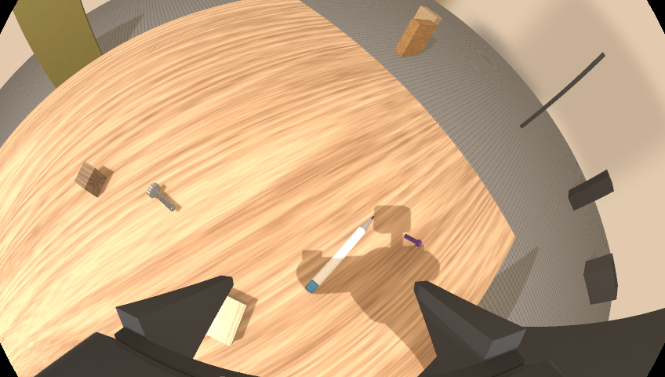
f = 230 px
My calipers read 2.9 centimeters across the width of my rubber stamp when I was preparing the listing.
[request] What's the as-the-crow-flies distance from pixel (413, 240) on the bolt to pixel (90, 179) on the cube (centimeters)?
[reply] ~44 centimeters
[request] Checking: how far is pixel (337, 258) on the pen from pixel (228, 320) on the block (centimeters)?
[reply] ~13.4 centimeters
